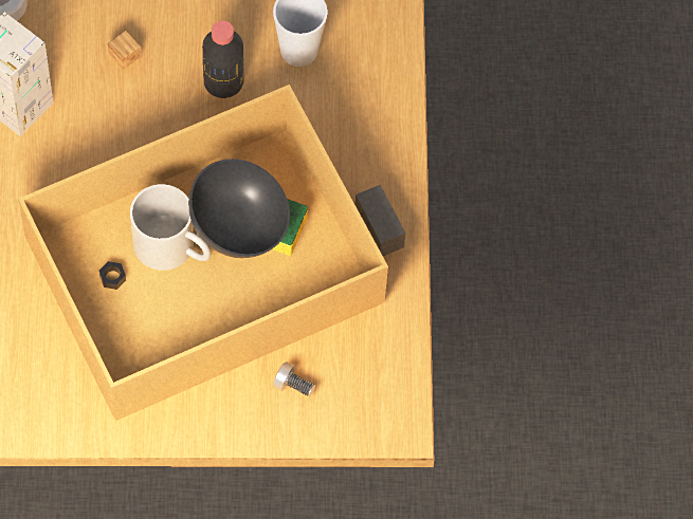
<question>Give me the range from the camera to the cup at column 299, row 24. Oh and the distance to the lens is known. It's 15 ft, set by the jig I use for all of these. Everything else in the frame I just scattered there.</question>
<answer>15 ft</answer>
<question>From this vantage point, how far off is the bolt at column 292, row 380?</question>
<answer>14.2 ft</answer>
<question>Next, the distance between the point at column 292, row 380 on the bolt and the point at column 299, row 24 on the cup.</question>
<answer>2 ft</answer>
